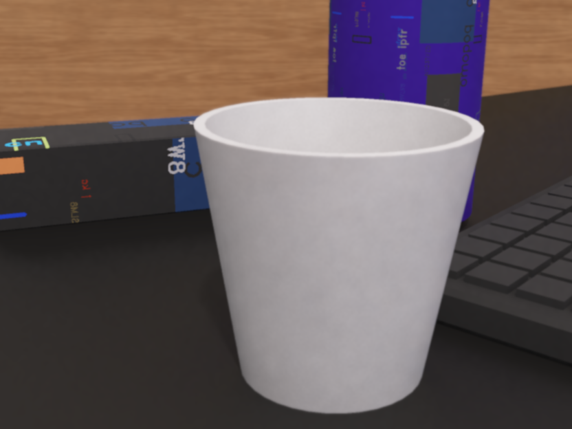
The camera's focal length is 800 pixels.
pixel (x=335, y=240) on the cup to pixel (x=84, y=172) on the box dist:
20.3 cm
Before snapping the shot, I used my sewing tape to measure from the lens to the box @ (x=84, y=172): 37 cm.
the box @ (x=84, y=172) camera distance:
37 cm
